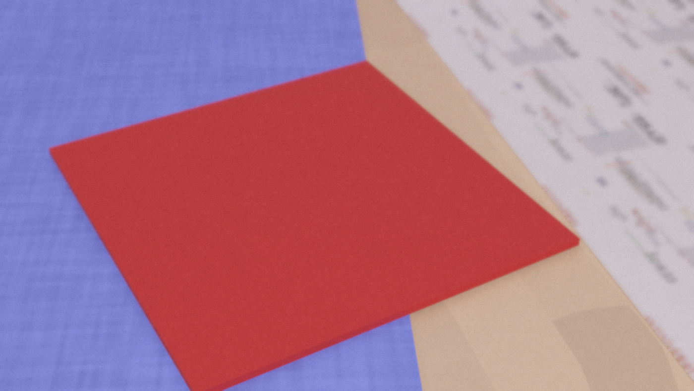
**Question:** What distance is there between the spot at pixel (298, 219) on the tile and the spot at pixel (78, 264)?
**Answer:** Approximately 5.5 cm

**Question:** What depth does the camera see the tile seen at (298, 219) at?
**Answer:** Approximately 24.9 cm

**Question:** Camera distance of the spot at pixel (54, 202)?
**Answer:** Approximately 25.7 cm

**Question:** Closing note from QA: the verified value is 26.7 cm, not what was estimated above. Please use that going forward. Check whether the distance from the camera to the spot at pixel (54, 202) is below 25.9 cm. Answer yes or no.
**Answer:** No

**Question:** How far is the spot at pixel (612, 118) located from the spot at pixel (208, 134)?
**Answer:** Approximately 150.6 cm

